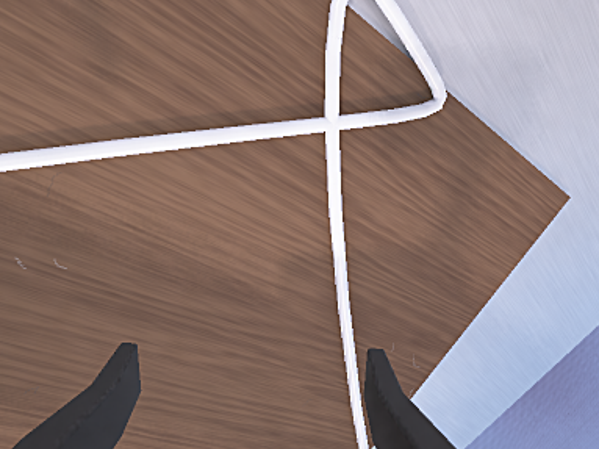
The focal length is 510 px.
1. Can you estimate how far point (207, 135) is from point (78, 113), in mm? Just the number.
44
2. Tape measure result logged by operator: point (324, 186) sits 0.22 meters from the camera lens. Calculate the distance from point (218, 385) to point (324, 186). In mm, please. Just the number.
111
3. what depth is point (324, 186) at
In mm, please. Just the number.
220
